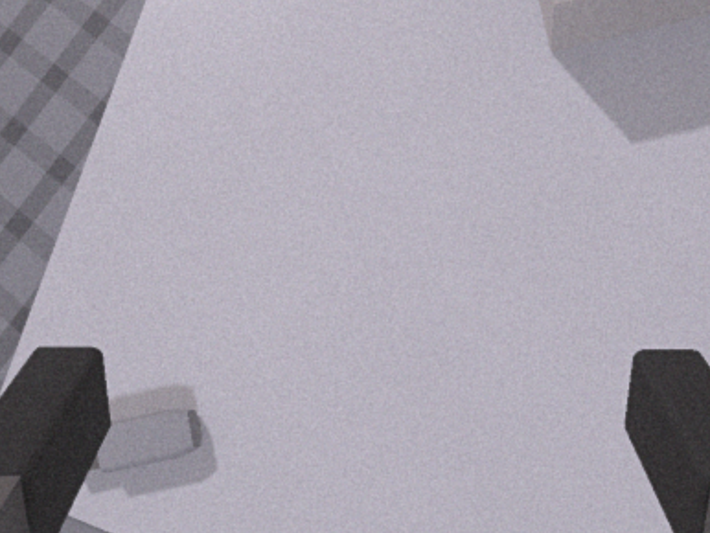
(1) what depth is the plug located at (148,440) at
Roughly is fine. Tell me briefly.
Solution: I'd say 29 centimeters.
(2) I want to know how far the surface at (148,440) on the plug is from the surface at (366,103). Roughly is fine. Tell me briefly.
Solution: They're about 13 centimeters apart.
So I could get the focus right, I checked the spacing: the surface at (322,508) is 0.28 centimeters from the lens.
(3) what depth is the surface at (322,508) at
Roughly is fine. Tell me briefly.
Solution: 0.28 centimeters can't be right. It looks like about 28 centimeters.
